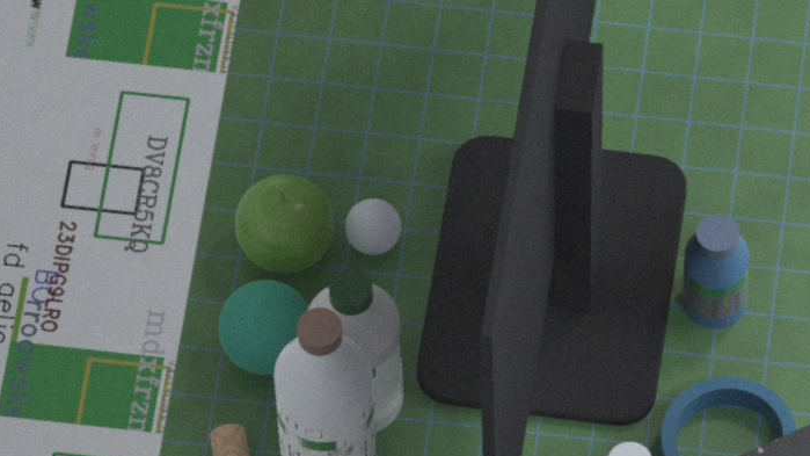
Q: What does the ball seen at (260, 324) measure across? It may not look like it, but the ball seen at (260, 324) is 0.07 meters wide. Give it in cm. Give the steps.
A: True size = 7.0 cm (your figure)
So the width is 7.0 cm.
